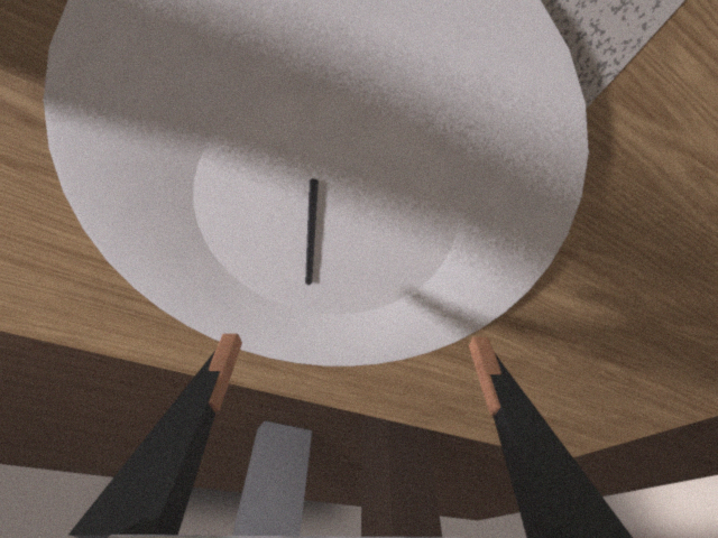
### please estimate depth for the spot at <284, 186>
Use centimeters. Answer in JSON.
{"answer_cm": 16.3}

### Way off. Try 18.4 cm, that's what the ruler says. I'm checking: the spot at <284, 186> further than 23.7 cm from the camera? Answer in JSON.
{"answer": false}

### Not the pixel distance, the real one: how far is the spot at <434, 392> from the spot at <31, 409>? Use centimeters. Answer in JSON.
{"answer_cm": 313.8}

